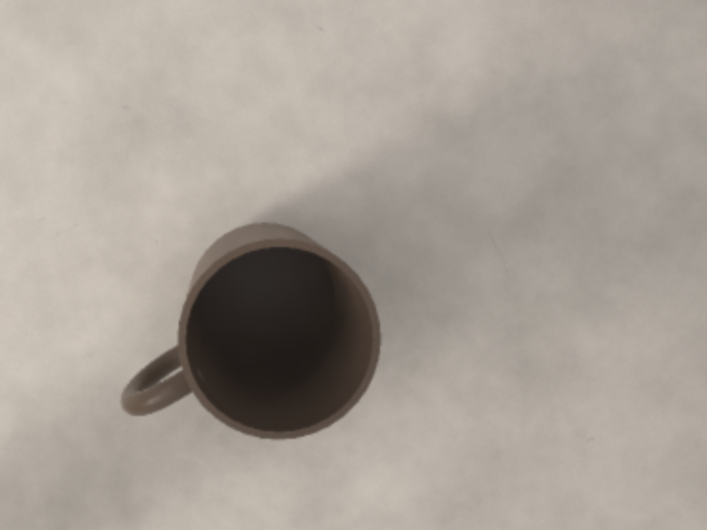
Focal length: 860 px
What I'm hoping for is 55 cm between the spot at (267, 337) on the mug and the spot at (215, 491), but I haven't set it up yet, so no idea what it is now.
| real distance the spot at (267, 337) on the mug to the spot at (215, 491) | 8.5 cm |
